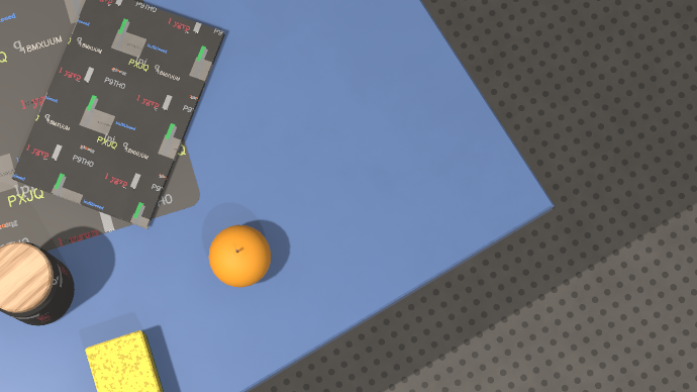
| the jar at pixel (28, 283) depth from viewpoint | 4.7 ft |
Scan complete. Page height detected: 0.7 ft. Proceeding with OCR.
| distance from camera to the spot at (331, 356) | 7.6 ft |
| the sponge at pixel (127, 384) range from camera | 4.9 ft |
